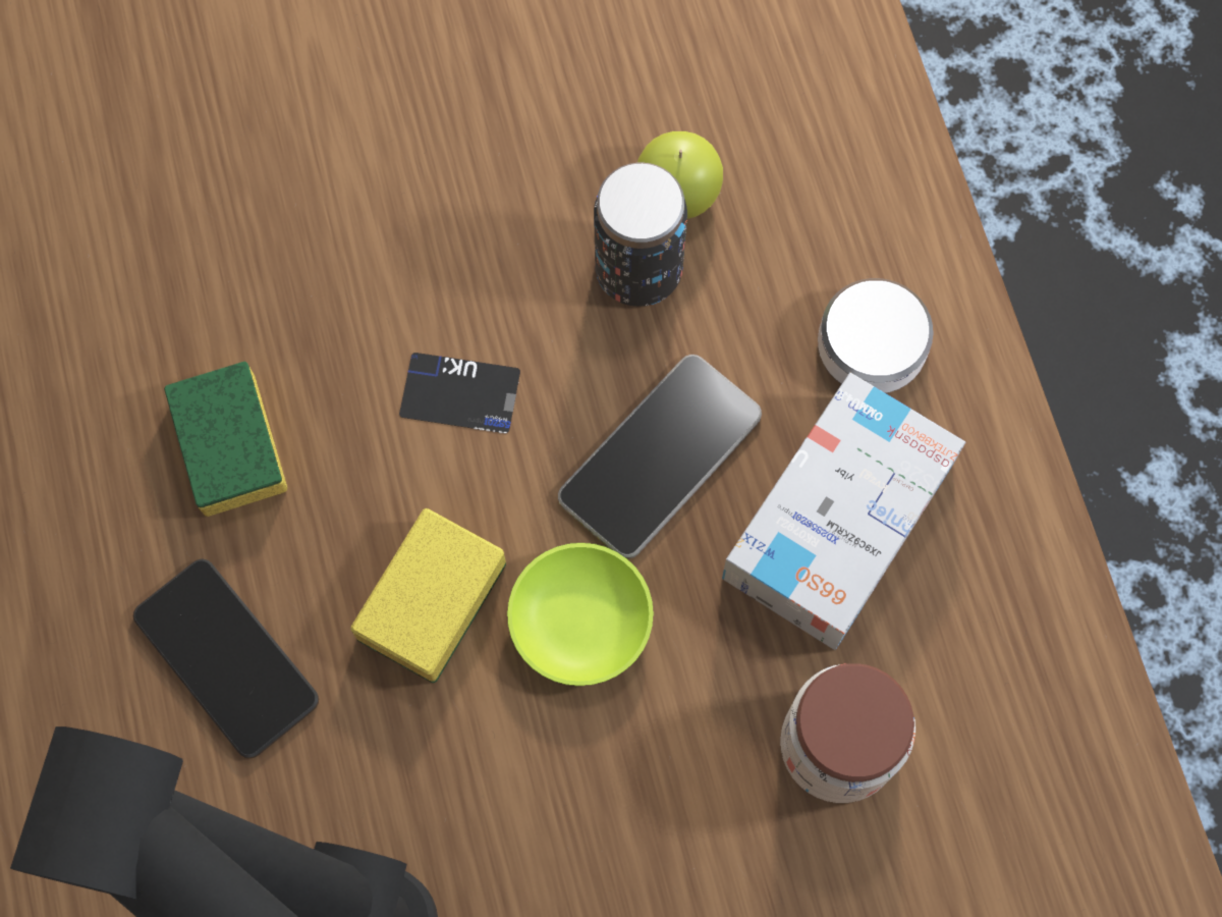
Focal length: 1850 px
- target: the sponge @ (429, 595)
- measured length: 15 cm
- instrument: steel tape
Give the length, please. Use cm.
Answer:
15 centimeters
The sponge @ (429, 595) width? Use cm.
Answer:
10 centimeters
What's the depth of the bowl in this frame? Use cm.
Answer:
190 centimeters
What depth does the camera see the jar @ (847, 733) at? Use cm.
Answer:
172 centimeters
